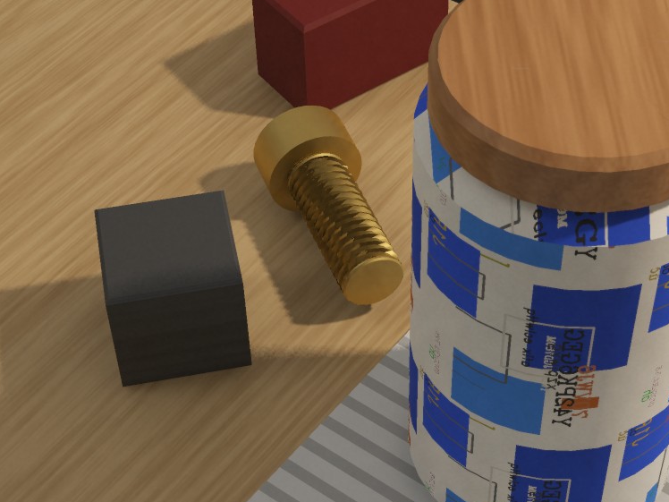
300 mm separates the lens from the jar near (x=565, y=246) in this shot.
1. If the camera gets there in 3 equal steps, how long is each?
100 mm
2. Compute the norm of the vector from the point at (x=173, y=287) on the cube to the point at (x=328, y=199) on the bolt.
65 mm
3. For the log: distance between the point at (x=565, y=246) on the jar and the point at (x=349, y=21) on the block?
211 mm
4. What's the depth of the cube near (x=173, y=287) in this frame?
407 mm
